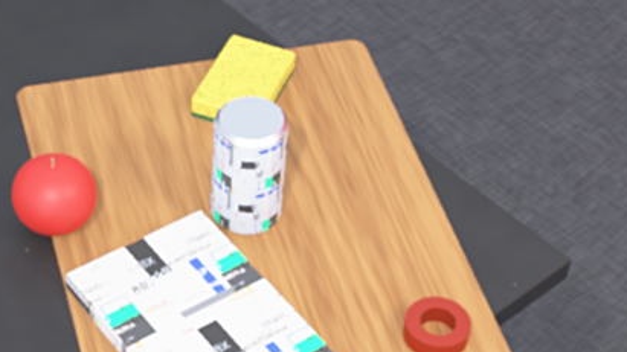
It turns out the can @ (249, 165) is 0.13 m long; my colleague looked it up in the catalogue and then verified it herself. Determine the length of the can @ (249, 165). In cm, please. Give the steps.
True size = 13.0 cm, as given
No estimate is needed, so the answer is 13.0 cm.
